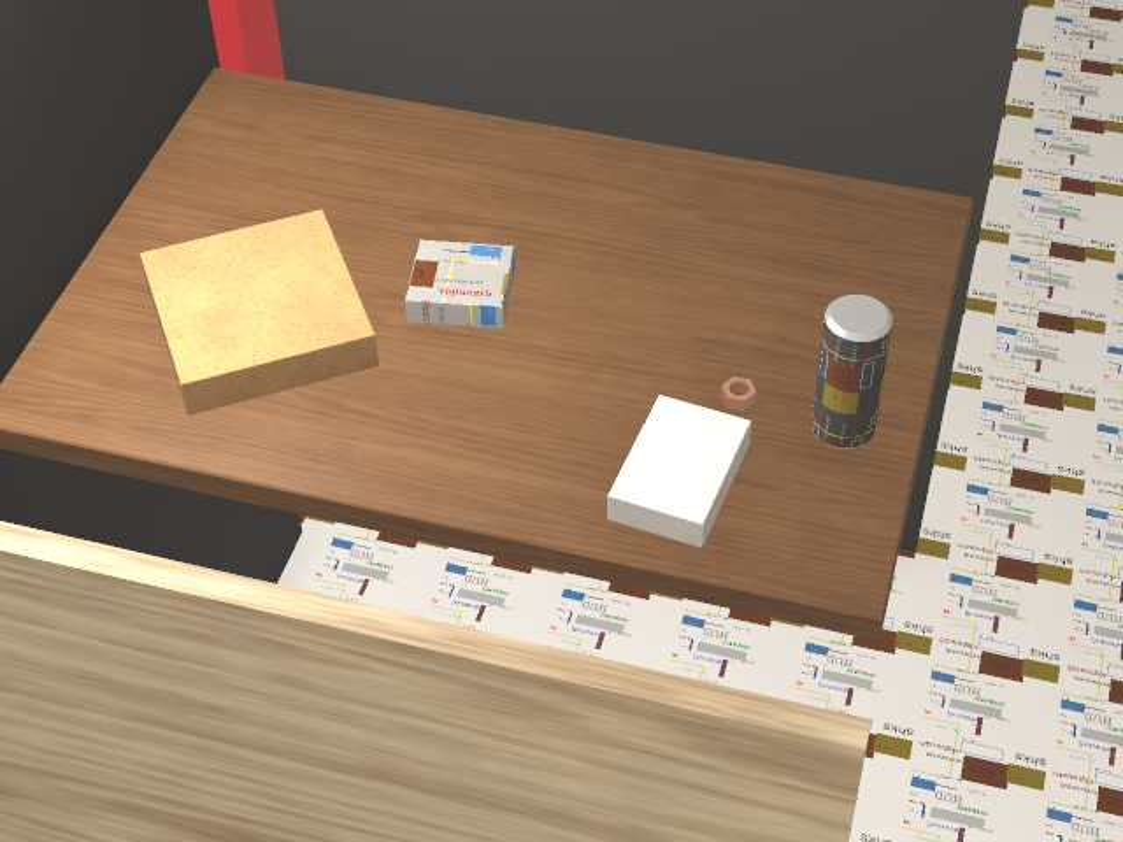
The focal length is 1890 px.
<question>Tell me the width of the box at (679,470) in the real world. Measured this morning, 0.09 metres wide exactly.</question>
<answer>0.09 metres wide.</answer>
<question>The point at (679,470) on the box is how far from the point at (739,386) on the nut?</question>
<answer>0.14 metres</answer>
